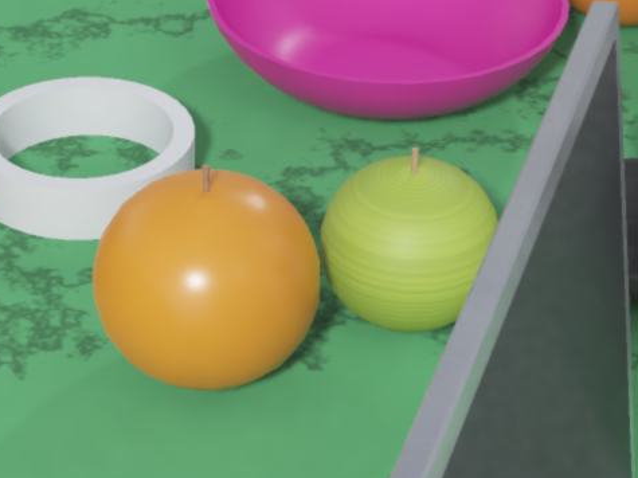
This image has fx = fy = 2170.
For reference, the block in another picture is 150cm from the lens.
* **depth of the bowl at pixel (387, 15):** 104.8cm.
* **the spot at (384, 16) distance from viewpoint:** 104.8cm.
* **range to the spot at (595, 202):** 63.2cm.
